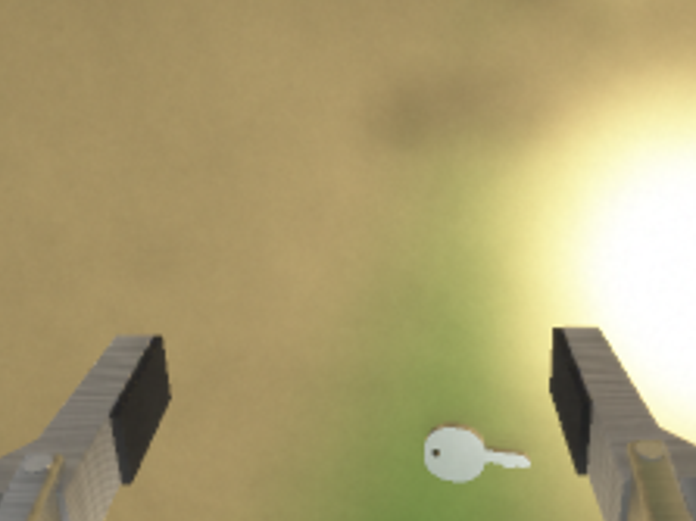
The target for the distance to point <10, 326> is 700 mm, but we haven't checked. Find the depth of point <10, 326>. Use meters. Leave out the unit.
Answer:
0.373
